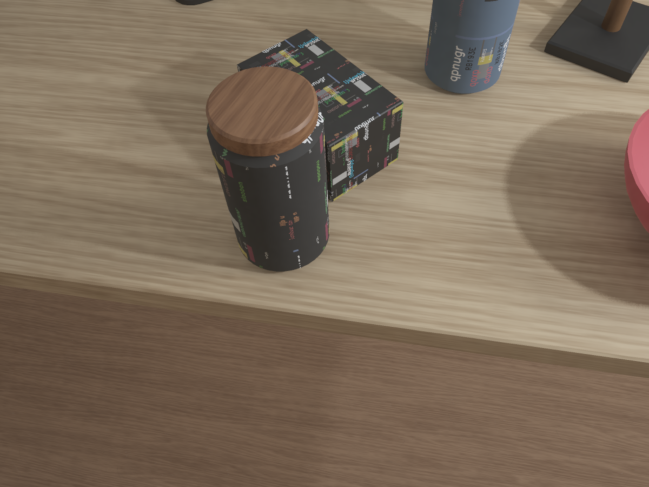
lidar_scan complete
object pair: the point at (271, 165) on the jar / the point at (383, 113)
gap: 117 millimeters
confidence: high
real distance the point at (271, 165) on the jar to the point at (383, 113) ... 117 millimeters
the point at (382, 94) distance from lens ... 379 millimeters
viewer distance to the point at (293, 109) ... 284 millimeters
